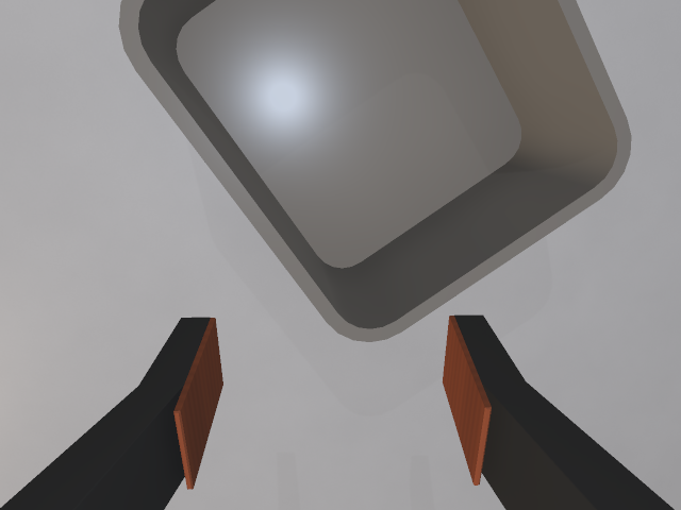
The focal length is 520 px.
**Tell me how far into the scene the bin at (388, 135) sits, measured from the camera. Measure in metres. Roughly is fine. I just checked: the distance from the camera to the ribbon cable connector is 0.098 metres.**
0.25

